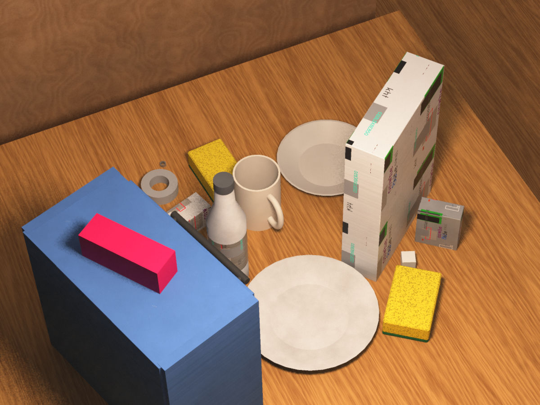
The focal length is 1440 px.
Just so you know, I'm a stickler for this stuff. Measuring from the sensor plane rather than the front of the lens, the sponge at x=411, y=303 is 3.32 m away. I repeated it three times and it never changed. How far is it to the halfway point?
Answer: 1.66 m
